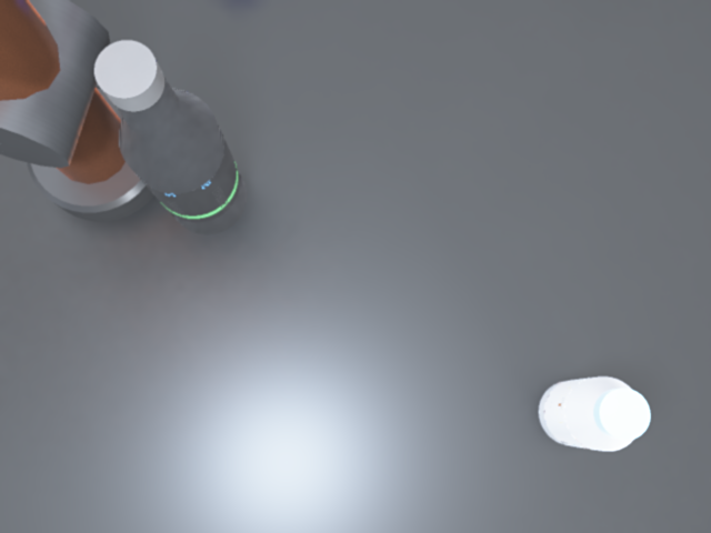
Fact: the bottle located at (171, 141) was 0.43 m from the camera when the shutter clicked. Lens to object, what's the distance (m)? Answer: 0.43 m
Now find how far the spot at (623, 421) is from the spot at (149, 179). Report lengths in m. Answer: about 0.316 m
